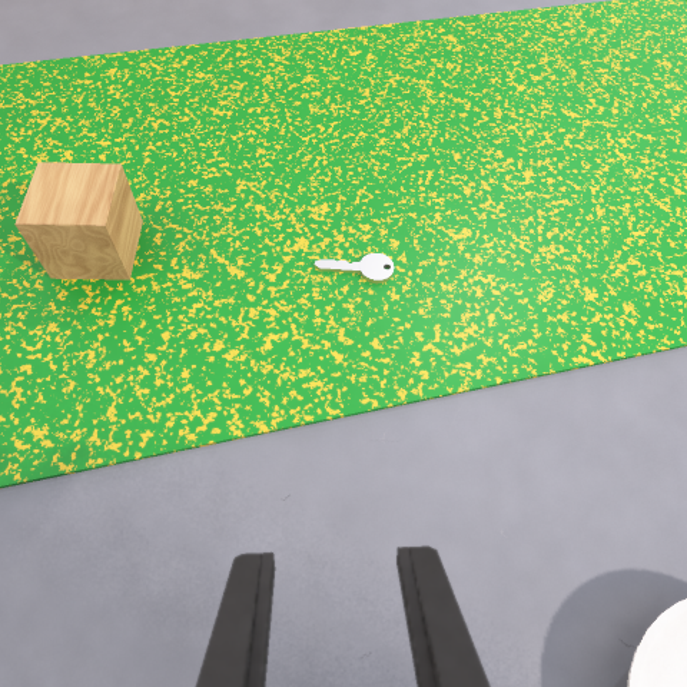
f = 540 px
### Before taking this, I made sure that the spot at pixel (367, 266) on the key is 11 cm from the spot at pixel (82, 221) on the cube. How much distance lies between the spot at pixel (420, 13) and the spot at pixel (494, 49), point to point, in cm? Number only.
5.5

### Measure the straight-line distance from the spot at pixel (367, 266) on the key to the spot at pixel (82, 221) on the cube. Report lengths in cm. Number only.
11

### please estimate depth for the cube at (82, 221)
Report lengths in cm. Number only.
19.4

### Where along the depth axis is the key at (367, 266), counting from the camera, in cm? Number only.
22.8

